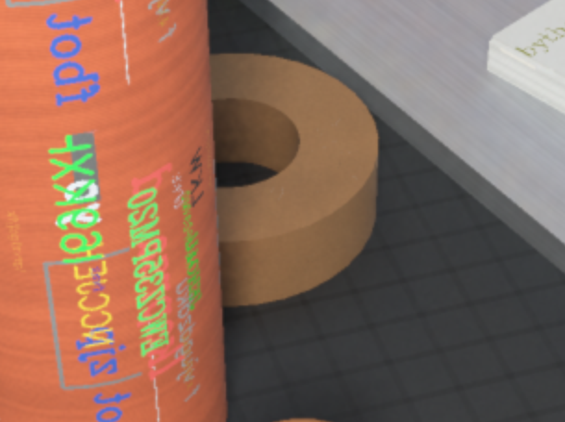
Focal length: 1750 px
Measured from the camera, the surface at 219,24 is 46.1 cm away.
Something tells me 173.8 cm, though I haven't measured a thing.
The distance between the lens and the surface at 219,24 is 46.1 cm.
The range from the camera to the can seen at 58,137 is 27 cm.
